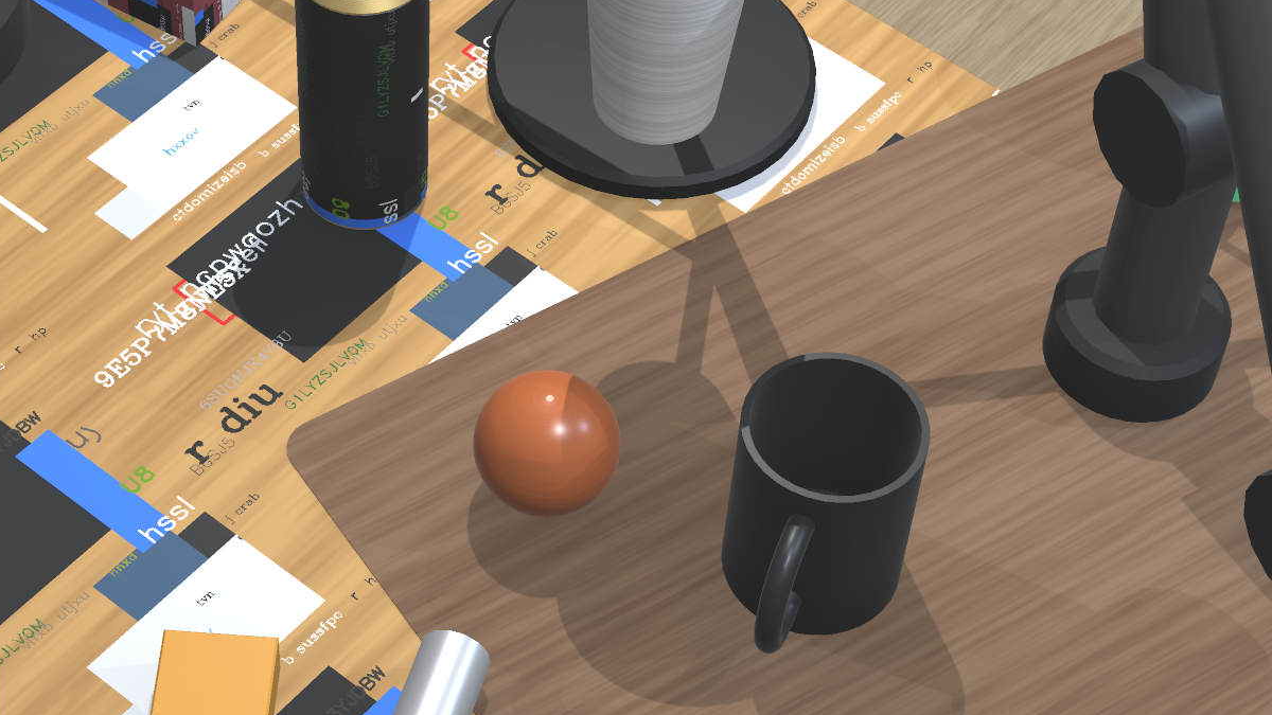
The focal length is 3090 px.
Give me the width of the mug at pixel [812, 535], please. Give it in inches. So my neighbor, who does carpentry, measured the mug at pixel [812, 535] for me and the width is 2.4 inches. 2.4 inches
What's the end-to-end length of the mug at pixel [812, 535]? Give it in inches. 3.8 inches
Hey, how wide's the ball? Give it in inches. 2 inches
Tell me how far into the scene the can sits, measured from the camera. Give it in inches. 43.3 inches
